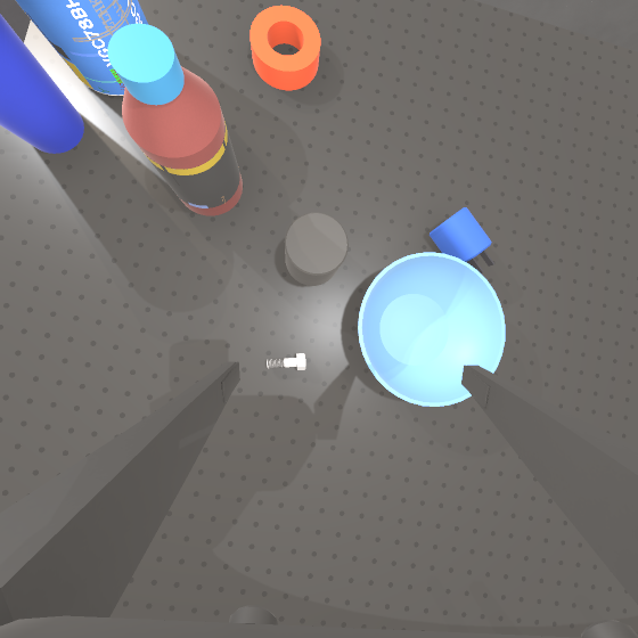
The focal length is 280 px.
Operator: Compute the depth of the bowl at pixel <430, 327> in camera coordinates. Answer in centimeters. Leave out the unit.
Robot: 25.9
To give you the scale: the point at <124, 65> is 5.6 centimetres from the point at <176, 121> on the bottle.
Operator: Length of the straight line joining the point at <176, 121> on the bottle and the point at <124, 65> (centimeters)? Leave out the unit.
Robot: 5.6
